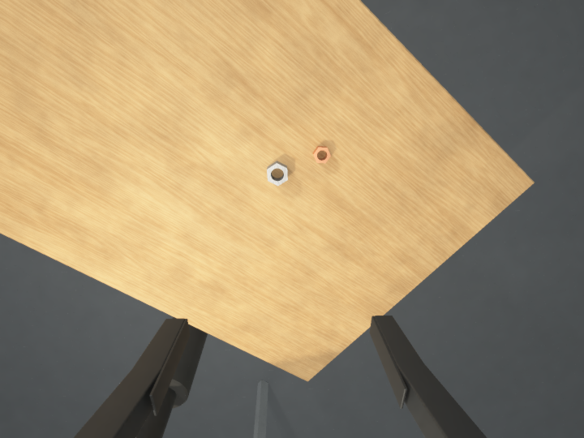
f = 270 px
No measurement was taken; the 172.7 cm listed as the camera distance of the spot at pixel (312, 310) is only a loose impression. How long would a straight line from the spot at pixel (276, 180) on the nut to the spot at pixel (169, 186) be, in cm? 14.2 cm
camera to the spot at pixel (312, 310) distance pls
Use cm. 45.6 cm
